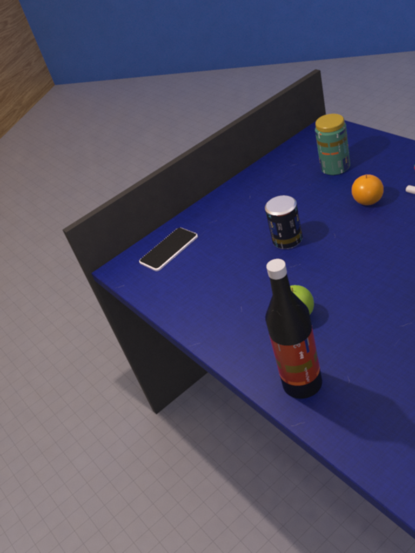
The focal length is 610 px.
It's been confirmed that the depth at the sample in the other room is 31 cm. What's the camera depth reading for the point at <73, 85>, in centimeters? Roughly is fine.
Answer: 435 cm.
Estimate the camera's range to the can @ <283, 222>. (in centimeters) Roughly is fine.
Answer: 141 cm.
